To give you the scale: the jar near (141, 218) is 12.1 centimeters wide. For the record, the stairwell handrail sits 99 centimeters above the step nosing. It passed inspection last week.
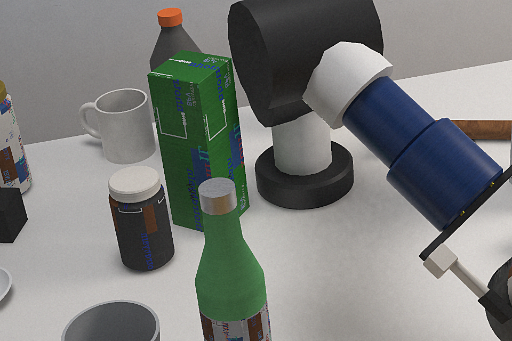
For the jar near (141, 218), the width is 12.1 centimeters.
